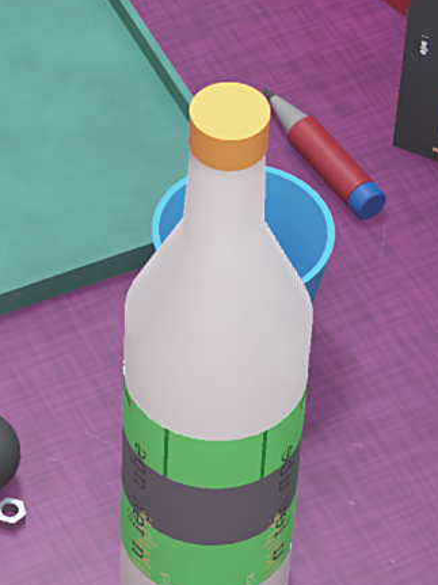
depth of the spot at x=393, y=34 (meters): 1.6
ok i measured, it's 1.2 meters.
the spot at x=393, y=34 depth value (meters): 1.2
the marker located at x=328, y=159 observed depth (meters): 1.1
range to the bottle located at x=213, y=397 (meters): 0.9
